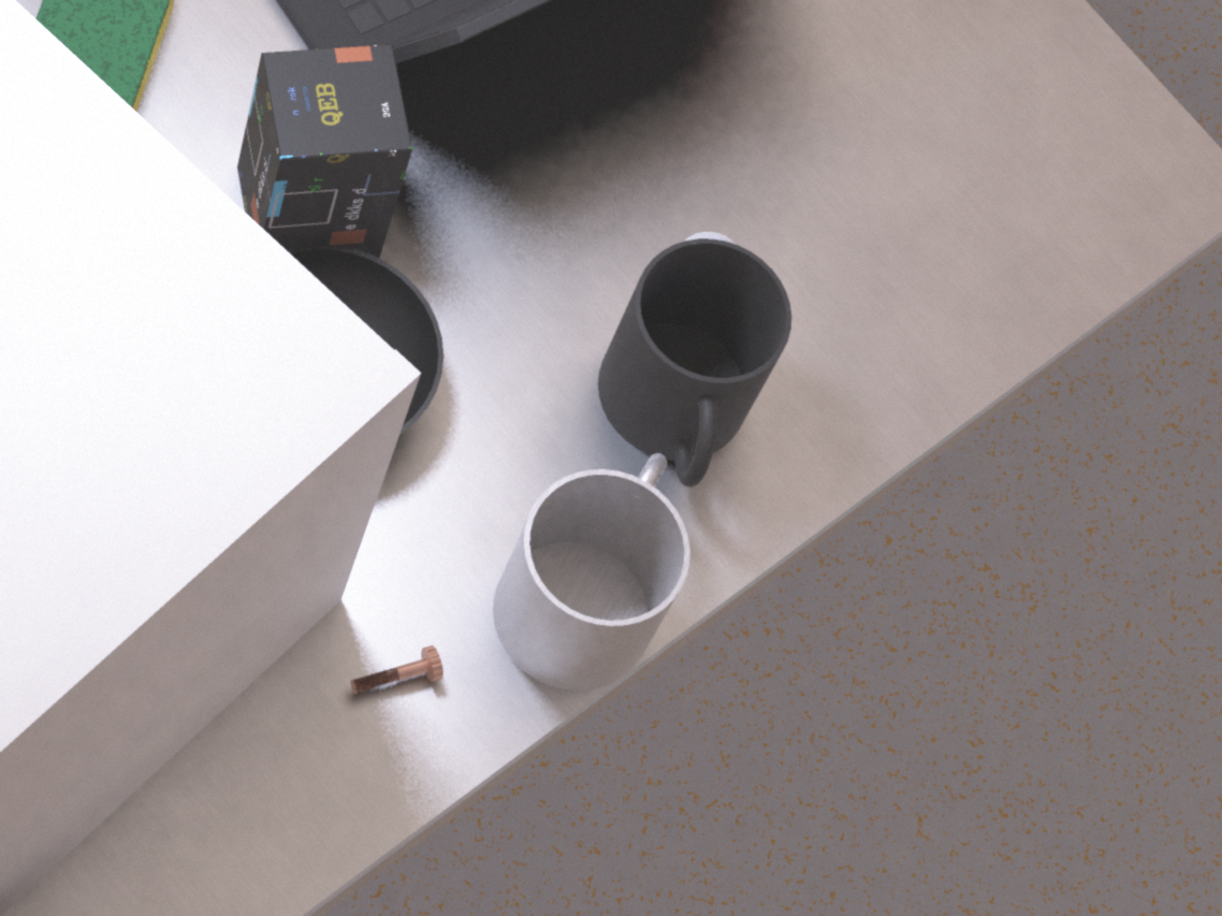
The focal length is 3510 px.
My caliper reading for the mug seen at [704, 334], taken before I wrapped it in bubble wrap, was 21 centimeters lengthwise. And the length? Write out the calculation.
Actual span ~ 21.0 cm (your figure)
There's nothing to calculate: the length is 21.0 cm.
